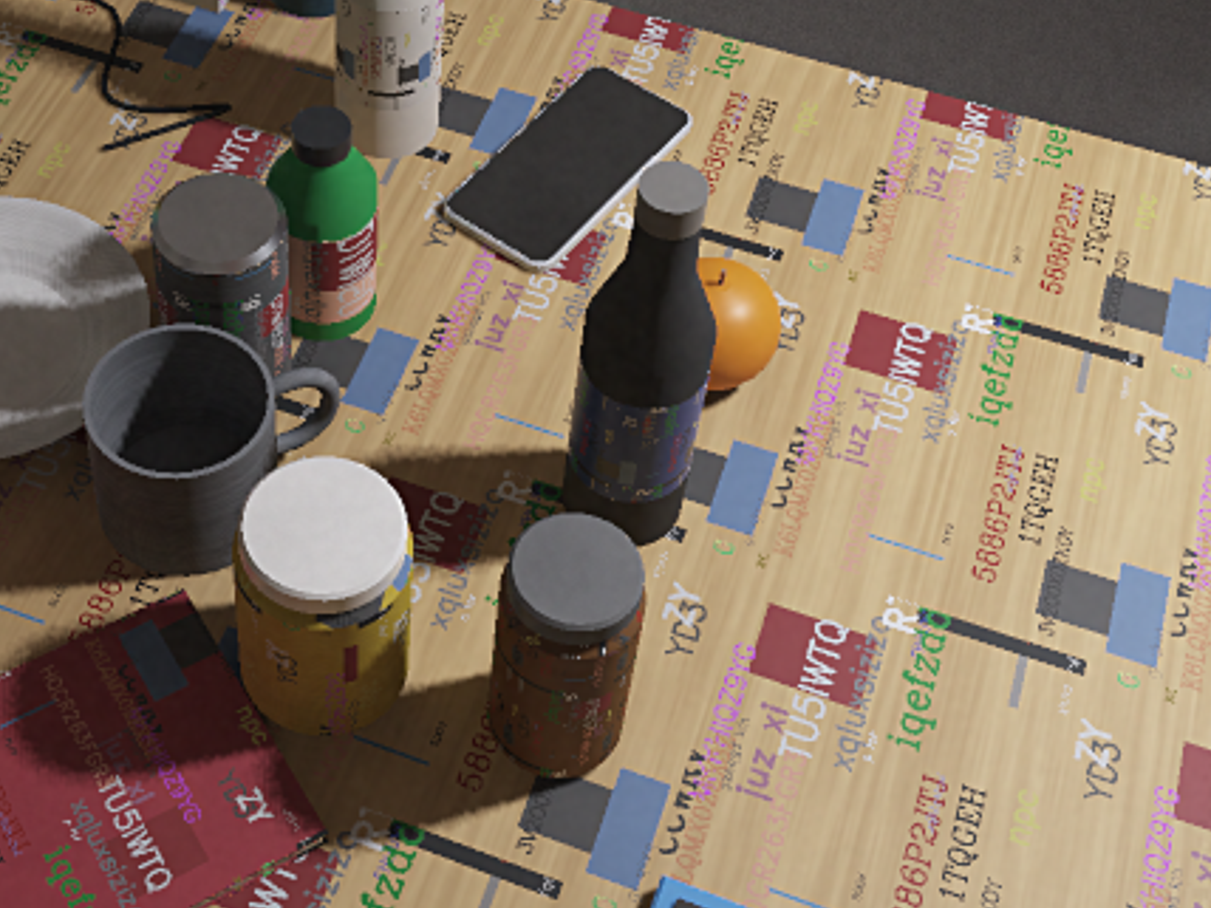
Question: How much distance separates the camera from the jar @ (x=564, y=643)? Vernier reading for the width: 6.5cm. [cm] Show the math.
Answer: Real size ≈ 6.5 cm (given)
Edges: (497, 638), (635, 652)
Size in pixels = √((635 - 497)² + (652 - 638)²) = 139 px
Focal length ≈ 2130 px
Distance = focal length × real size / size in pixels = 2130 × 6.5 / 139 = 99.6 cm
